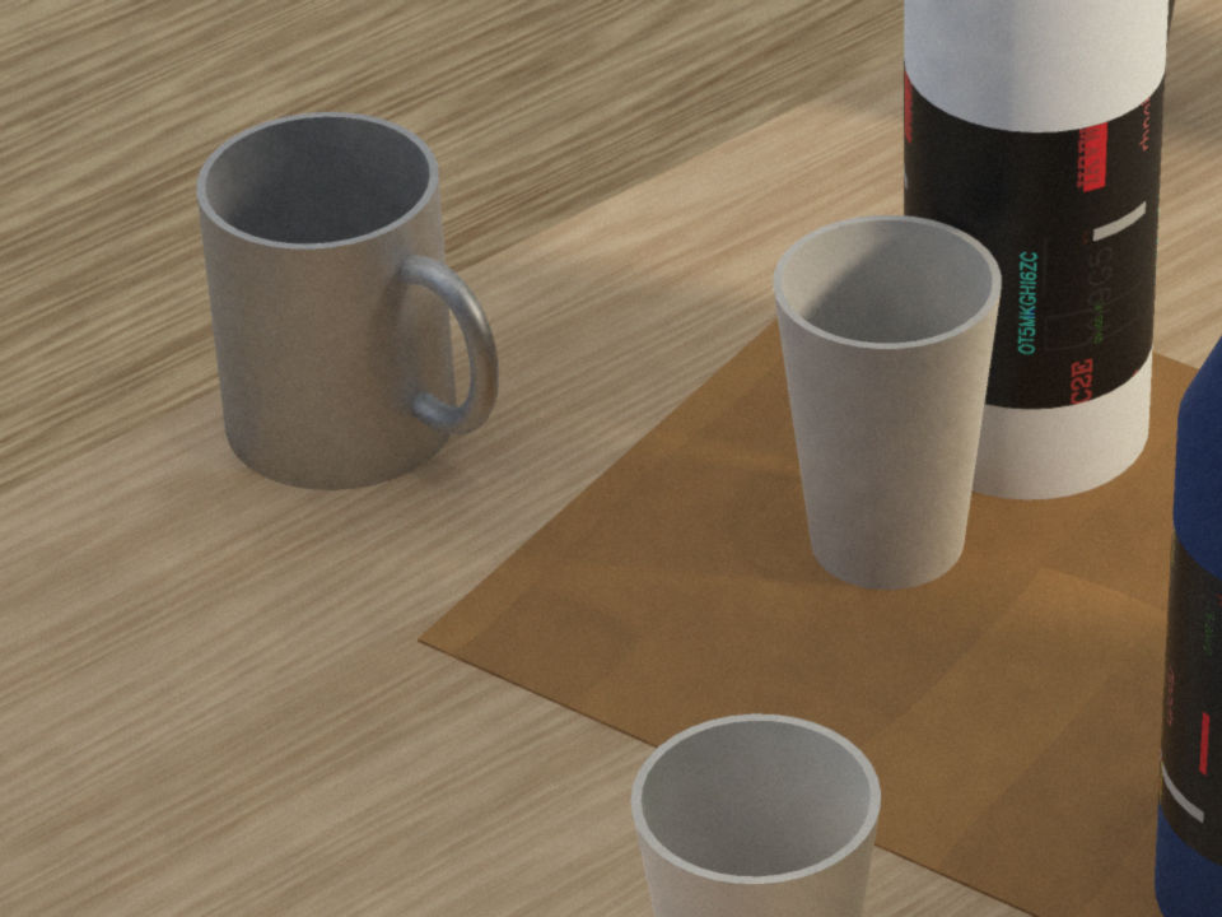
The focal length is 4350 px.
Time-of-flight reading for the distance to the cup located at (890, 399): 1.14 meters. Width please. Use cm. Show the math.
Distance = 114.0 cm (as stated)
Edge pixels: (792, 415), (985, 388)
Size in the image = sqrt((985 - 792)^2 + (415 - 388)^2) = 195 px
Physical size = distance * size in the image / focal length = 114.0 * 195 / 4350 = 5.1 cm
